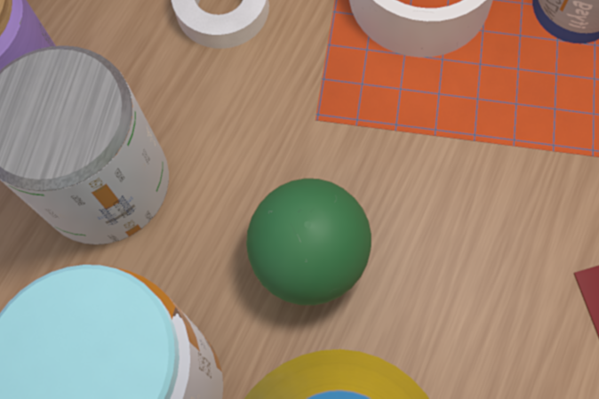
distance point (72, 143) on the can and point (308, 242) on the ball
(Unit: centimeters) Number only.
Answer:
12.3
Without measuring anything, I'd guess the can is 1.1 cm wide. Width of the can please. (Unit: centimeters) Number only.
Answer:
7
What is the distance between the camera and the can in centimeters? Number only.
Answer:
40.2
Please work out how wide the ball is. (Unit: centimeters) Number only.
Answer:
6.4
